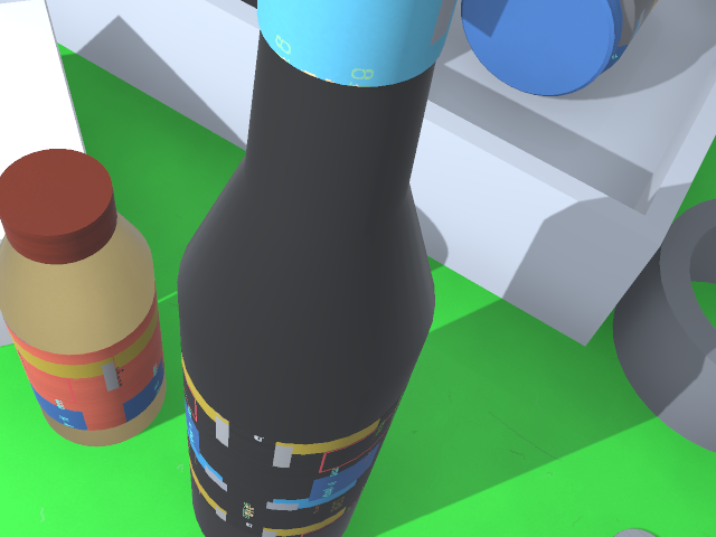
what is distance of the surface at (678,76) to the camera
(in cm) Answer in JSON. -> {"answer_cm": 46.8}
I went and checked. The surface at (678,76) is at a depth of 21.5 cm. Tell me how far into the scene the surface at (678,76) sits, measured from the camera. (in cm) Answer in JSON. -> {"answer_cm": 21.5}
